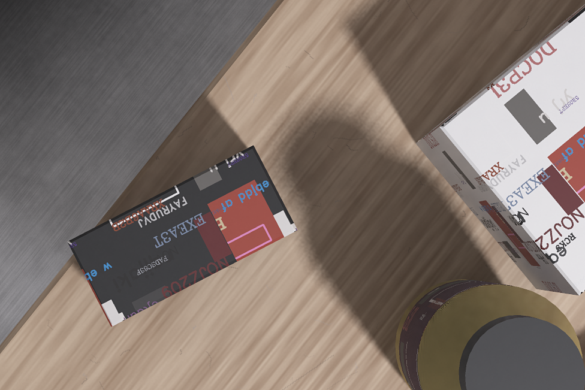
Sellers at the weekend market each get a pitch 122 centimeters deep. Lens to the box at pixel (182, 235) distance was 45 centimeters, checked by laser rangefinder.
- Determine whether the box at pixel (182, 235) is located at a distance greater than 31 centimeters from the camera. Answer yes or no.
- yes
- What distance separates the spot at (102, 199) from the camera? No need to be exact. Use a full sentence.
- Seen from the camera, the spot at (102, 199) lies at a depth of 128 centimeters.
